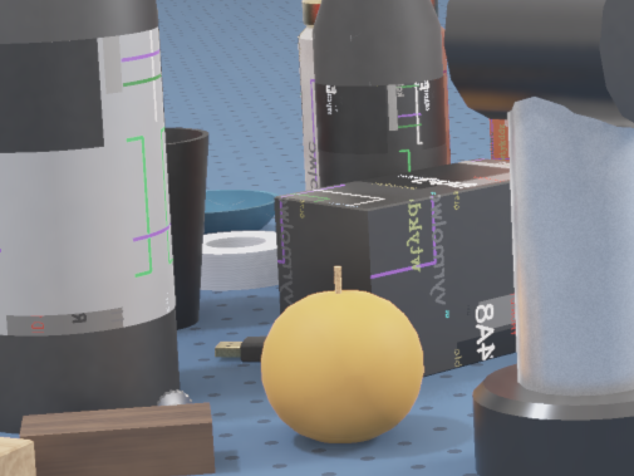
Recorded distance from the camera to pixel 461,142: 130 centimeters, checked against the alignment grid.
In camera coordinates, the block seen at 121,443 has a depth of 65.4 centimeters.
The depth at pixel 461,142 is 130 centimeters.
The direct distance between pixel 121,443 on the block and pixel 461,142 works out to 67 centimeters.
